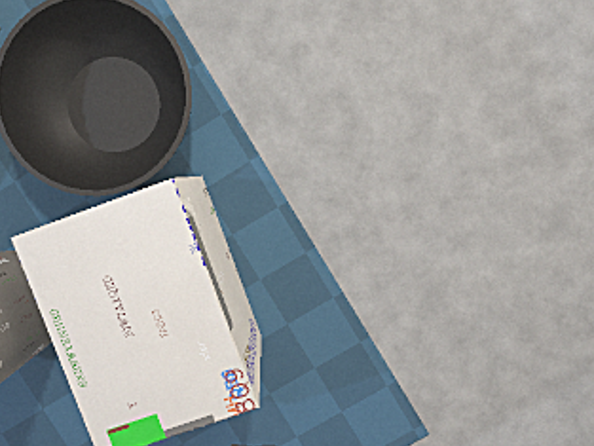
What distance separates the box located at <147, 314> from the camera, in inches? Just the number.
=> 7.6
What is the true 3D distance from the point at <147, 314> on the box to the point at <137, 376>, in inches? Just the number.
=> 1.1
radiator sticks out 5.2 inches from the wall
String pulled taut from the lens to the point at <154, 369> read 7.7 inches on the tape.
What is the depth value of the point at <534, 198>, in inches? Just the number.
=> 49.8
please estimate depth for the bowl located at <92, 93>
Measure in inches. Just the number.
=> 10.3
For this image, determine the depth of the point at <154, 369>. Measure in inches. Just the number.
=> 7.7
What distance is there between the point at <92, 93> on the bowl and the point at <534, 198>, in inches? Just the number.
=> 48.8
